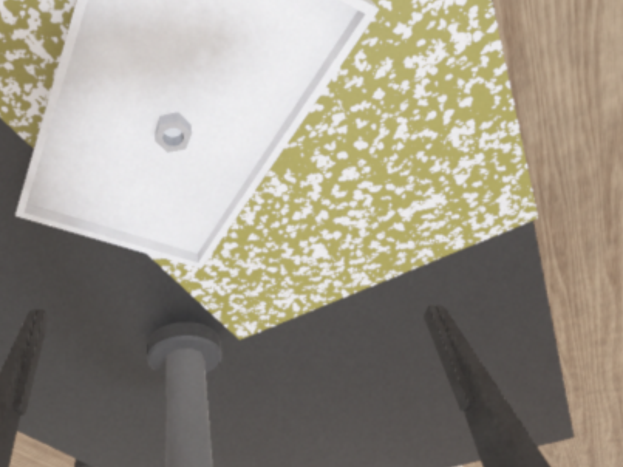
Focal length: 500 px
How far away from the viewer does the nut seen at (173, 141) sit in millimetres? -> The nut seen at (173, 141) sits 381 mm from the camera.
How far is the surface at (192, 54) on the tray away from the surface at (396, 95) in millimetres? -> A straight line from the surface at (192, 54) on the tray to the surface at (396, 95) would be 161 mm long.
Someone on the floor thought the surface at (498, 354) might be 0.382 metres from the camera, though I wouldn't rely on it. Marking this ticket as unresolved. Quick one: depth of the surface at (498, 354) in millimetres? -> The camera is separated from the surface at (498, 354) by 738 mm.
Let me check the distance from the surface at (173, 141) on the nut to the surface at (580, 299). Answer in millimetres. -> The distance from the surface at (173, 141) on the nut to the surface at (580, 299) is 1913 mm.
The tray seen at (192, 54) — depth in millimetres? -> Measured from the camera, the tray seen at (192, 54) is 346 mm away.
